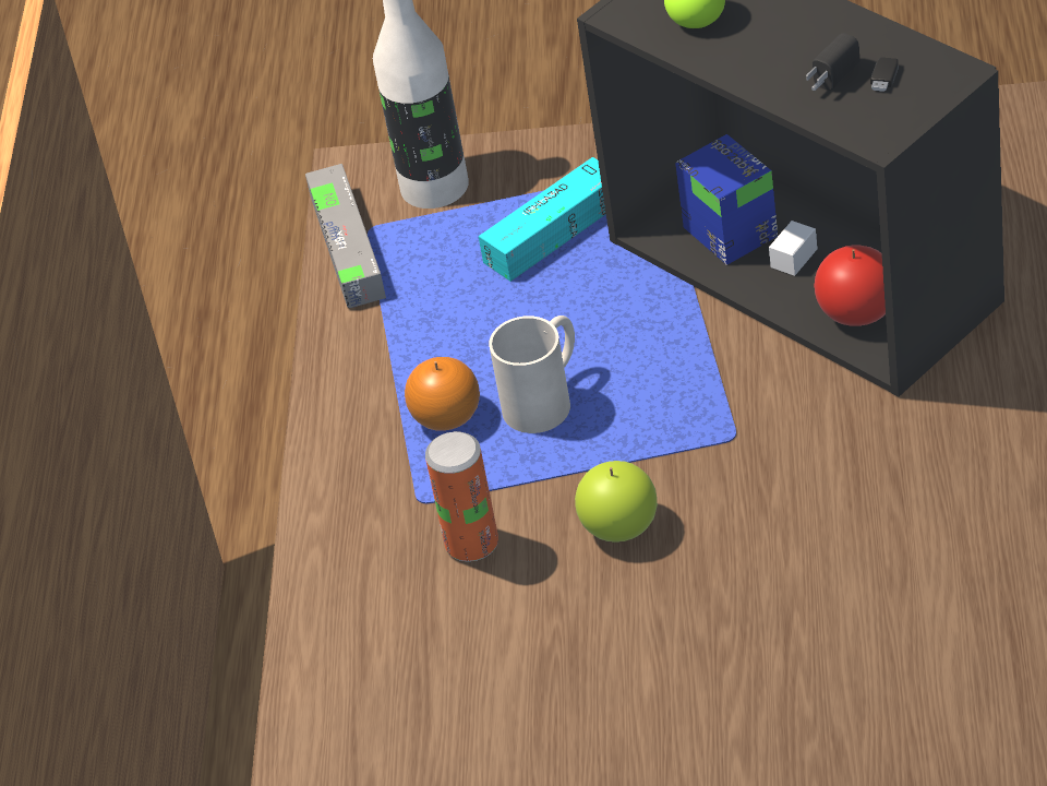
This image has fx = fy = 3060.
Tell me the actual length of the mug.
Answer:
Approx. 0.12 m
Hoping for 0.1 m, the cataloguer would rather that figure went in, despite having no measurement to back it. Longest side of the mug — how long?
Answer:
Approx. 0.12 m
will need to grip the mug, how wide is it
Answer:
Approx. 0.07 m
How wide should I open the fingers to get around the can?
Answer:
Approx. 0.05 m
